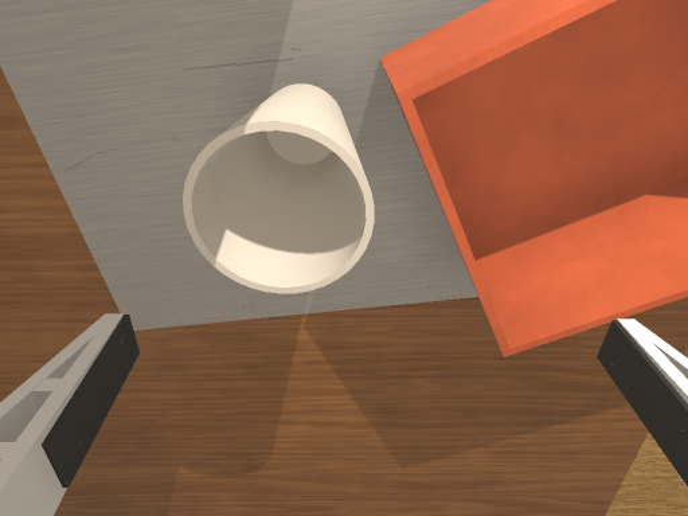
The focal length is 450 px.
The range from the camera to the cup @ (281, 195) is 9 inches.
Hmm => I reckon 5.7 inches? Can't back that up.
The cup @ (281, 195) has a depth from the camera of 9 inches.
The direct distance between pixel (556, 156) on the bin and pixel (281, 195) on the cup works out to 6.3 inches.
